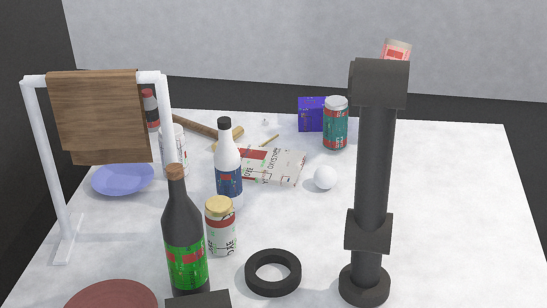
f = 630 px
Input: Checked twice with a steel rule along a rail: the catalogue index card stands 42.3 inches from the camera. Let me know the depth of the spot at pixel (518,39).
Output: around 138.6 inches
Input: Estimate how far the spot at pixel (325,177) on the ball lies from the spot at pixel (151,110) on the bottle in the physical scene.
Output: around 21.3 inches
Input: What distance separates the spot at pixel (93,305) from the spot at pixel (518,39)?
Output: around 119.2 inches
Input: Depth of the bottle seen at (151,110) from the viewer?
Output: around 67.3 inches
